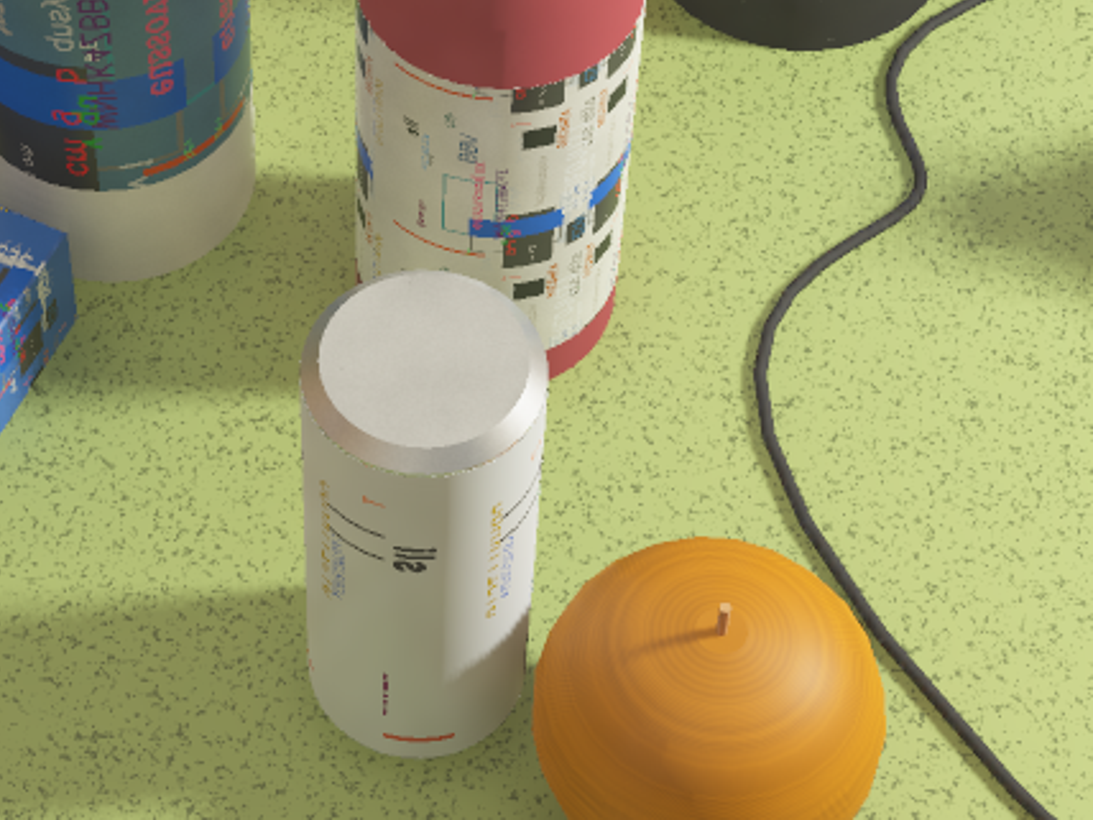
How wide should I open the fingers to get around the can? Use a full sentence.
The can measures 5.1 cm across.
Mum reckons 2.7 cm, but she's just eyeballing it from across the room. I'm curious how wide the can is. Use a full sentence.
The can measures 5.1 cm across.
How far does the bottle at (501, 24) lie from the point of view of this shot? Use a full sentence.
The camera is separated from the bottle at (501, 24) by 72.4 cm.
